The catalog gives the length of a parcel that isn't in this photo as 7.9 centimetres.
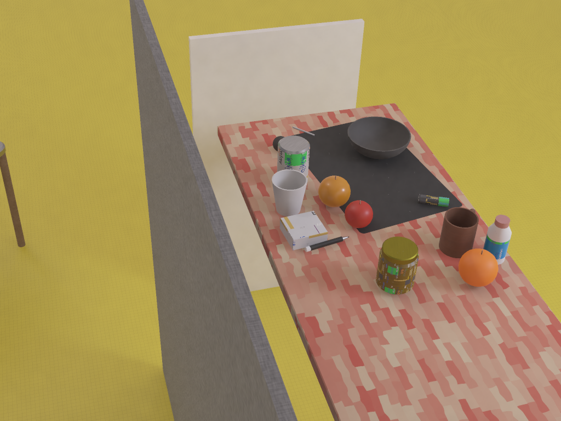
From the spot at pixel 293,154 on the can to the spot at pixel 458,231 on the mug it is 41 centimetres.
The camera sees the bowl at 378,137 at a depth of 210 centimetres.
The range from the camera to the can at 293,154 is 185 centimetres.
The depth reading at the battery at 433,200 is 188 centimetres.
